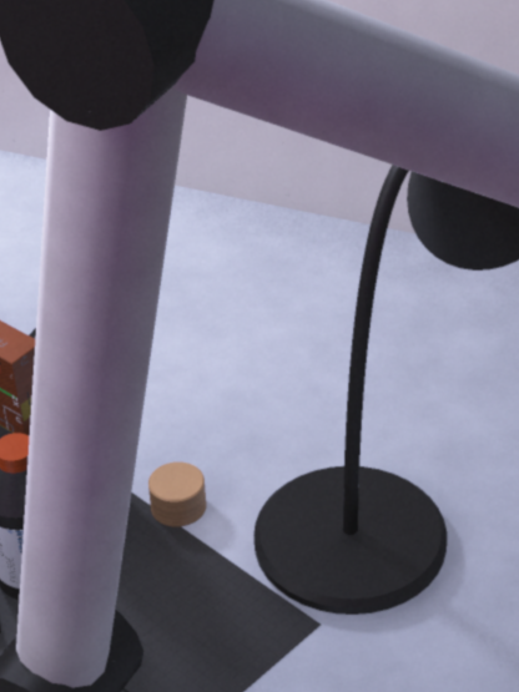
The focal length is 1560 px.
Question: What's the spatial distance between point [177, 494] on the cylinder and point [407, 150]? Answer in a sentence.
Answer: From point [177, 494] on the cylinder to point [407, 150] it is 60.9 cm.

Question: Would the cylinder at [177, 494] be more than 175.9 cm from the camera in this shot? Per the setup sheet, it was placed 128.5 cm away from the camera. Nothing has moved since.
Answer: nope

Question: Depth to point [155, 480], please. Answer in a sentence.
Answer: Point [155, 480] is at a depth of 129.8 cm.

